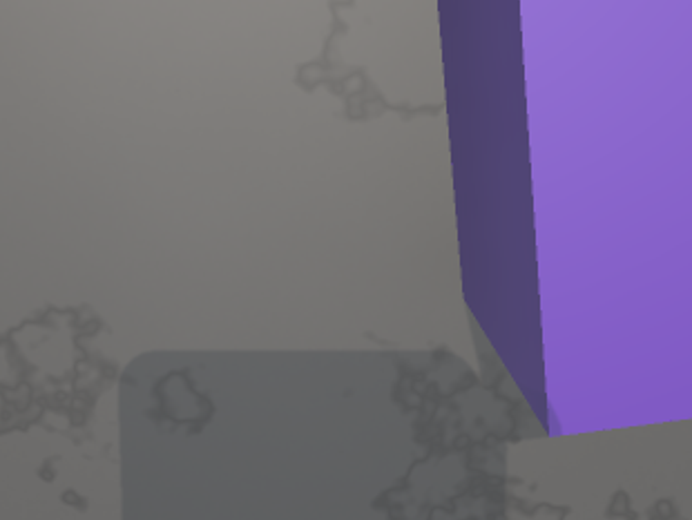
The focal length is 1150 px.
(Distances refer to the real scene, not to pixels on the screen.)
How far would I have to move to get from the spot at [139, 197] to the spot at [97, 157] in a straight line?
about 7 millimeters
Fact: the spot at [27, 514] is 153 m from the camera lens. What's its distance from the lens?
It looks closer to 153 millimeters, so I'd double-check that 153 m.
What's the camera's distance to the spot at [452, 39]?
about 132 millimeters
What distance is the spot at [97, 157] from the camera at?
about 137 millimeters
